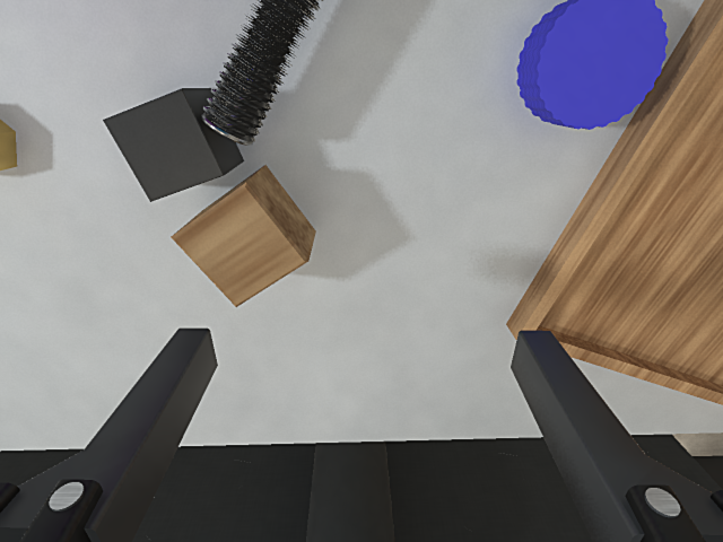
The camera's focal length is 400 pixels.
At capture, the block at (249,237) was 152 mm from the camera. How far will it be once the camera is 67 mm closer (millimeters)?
That would be 85 mm.
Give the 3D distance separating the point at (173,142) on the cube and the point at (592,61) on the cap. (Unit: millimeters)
Straight line: 155 mm.
